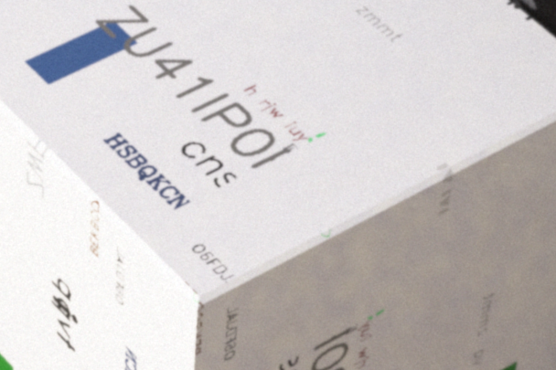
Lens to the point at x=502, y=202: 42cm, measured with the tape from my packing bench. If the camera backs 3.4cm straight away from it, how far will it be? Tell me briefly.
Going by the figure you gave, it's 45.4cm.

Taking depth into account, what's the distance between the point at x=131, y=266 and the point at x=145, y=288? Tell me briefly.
It comes to 0.4cm.

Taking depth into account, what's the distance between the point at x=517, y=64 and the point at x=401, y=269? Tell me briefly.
It comes to 3.4cm.

